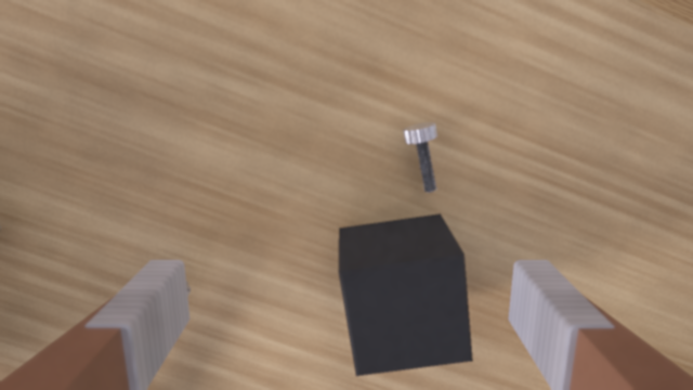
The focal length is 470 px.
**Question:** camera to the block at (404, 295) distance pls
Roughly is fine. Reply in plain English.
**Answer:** 12 centimeters, roughly.

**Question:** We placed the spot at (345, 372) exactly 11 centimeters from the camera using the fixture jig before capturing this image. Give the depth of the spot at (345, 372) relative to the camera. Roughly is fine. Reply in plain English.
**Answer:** That's 11 centimeters.

